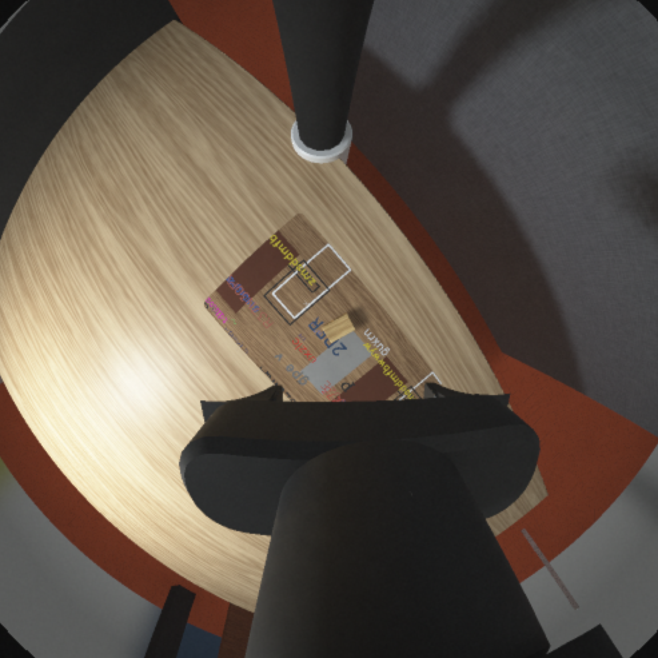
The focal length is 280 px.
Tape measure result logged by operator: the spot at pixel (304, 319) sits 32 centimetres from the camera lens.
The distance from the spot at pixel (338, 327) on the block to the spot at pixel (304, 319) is 4 centimetres.
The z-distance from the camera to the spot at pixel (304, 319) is 32 centimetres.
